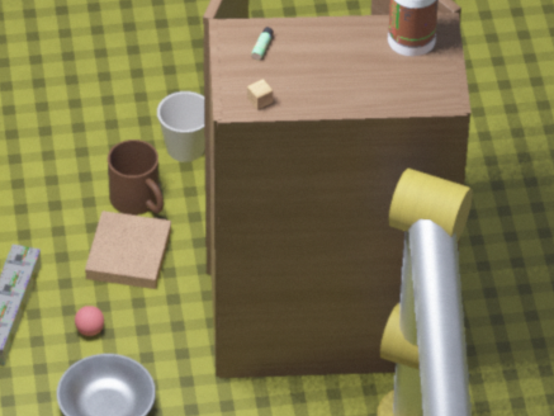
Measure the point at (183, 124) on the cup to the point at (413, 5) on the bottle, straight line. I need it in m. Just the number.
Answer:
0.77
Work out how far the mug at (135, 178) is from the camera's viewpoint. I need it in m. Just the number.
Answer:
4.37
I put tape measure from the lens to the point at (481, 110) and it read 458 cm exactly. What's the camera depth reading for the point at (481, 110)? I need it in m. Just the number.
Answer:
4.58
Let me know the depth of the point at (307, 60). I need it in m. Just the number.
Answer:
3.9
